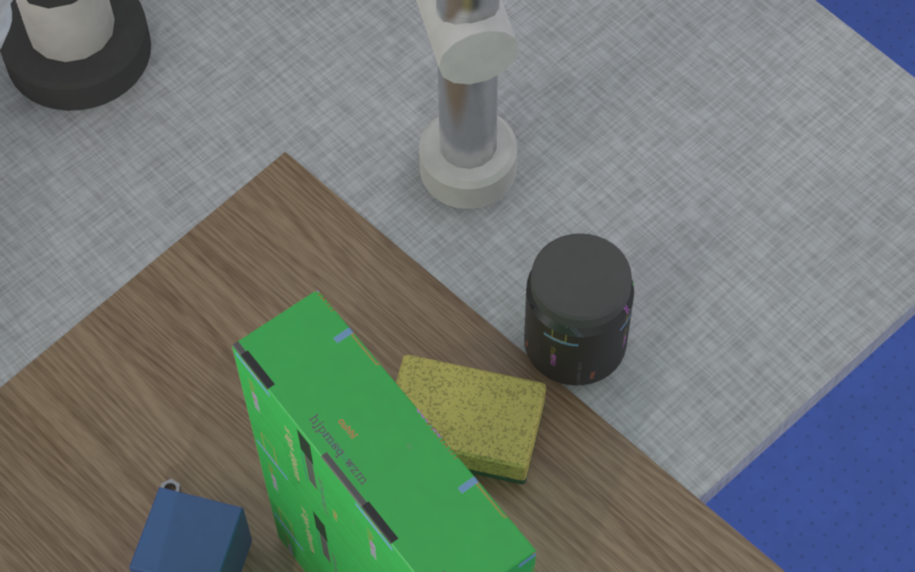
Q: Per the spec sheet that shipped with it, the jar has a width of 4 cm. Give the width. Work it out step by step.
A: Real span ≈ 4.0 cm (your figure)
There's nothing to calculate: the width is 4.0 cm.
